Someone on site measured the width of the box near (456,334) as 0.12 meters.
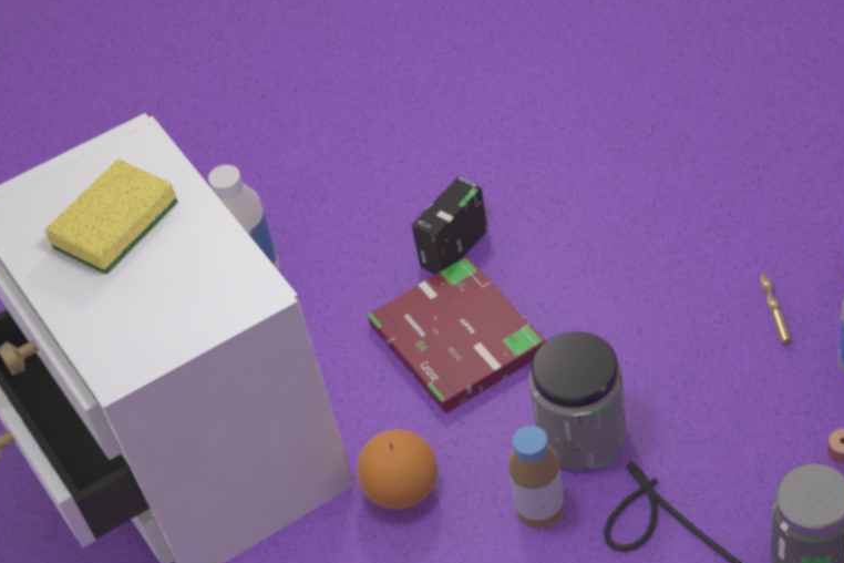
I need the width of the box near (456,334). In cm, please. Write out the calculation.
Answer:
Physical size ≈ 12.0 cm, as given
So the width is 12.0 cm.
